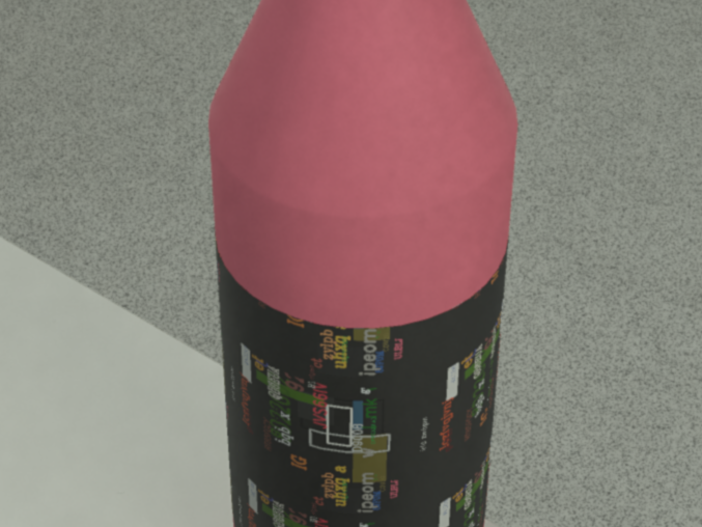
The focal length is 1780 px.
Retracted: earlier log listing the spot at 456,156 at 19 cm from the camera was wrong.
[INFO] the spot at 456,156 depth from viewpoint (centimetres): 41
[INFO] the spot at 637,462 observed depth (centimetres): 154
